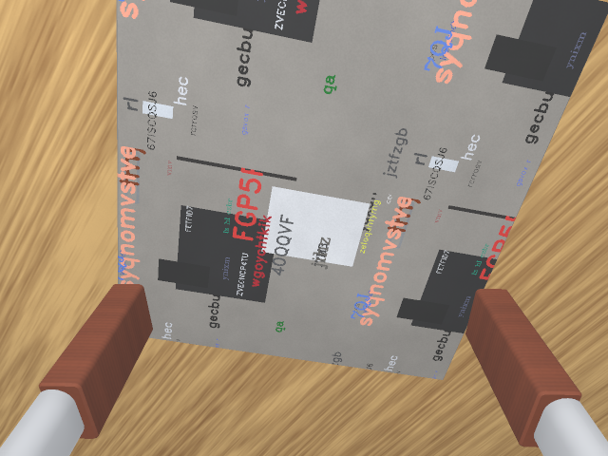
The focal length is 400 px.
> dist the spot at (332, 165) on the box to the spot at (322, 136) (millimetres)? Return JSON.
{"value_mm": 15}
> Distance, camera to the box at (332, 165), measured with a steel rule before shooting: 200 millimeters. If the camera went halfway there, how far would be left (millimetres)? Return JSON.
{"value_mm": 100}
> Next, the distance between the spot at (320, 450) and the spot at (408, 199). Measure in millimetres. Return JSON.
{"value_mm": 251}
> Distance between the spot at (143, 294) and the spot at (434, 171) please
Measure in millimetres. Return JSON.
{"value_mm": 147}
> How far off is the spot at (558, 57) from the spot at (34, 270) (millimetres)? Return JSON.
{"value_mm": 324}
